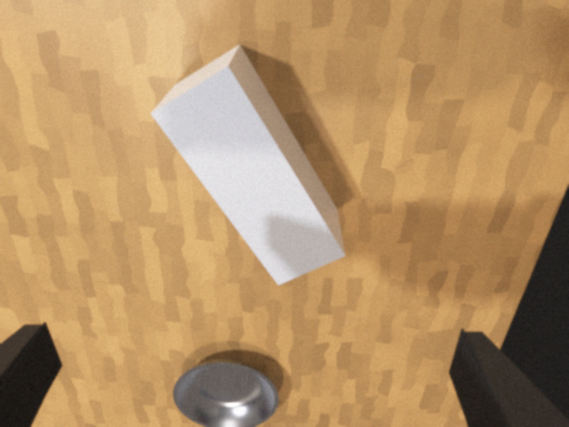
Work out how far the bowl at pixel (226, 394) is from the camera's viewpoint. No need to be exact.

around 34 cm

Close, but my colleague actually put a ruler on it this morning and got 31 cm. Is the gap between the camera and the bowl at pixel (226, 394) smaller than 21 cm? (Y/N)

N

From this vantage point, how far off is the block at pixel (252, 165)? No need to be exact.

around 18 cm

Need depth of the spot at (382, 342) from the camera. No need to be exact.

around 29 cm

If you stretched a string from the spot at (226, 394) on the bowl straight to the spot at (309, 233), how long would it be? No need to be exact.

around 17 cm

